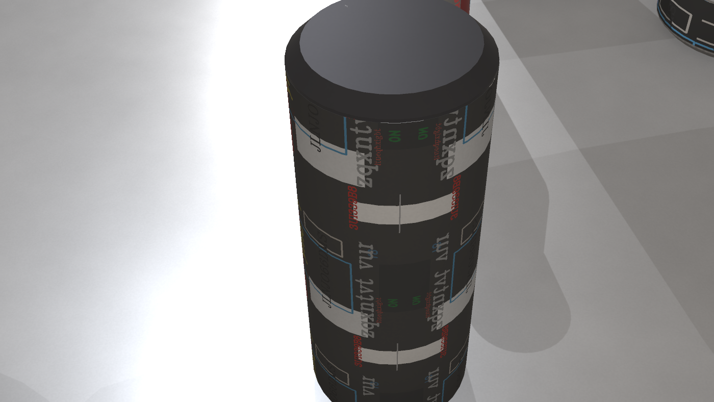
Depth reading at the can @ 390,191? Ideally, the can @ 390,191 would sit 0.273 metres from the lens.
about 0.211 metres
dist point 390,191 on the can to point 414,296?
about 0.041 metres
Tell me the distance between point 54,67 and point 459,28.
about 0.29 metres
